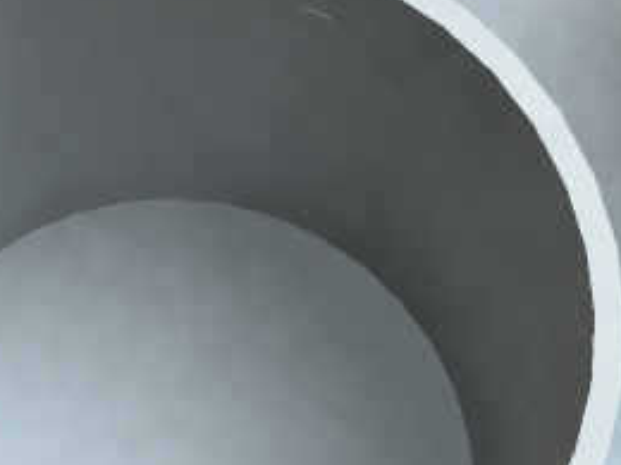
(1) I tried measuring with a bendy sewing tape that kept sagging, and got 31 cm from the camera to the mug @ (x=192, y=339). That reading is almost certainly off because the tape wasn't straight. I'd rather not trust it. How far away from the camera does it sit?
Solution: Somewhere near 29.6 cm.
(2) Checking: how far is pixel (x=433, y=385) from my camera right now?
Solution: Pixel (x=433, y=385) sits about 29.7 cm away.
